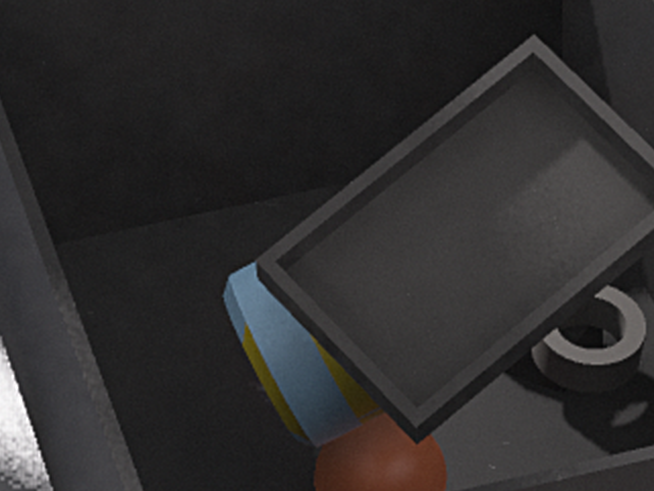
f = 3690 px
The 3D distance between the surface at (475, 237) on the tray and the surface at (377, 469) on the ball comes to 0.11 m.
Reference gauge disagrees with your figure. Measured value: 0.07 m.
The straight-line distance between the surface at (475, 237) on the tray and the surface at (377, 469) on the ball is 0.07 m.
